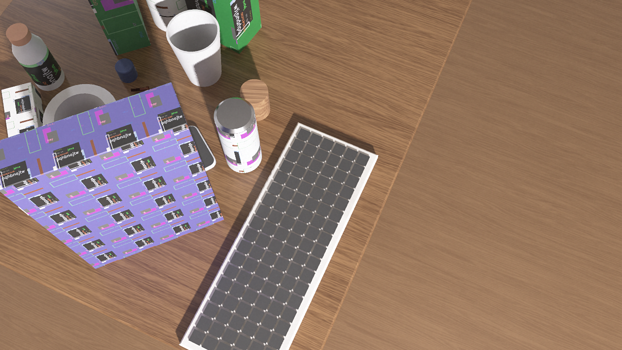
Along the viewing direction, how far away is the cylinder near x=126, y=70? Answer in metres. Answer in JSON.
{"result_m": 0.941}
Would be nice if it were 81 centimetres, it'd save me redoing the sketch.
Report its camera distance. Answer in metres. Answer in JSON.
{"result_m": 0.941}
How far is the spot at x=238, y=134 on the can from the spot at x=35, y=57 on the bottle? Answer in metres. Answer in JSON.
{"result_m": 0.339}
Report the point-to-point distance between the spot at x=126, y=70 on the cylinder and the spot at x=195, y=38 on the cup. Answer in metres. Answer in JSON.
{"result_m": 0.117}
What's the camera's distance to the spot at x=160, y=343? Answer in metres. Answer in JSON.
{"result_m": 1.648}
